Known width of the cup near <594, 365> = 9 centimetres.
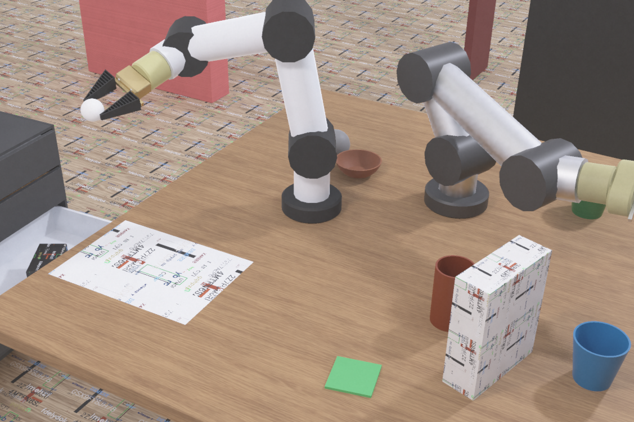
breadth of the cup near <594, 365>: 9 centimetres
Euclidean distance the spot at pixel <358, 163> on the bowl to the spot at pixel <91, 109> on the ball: 72 centimetres
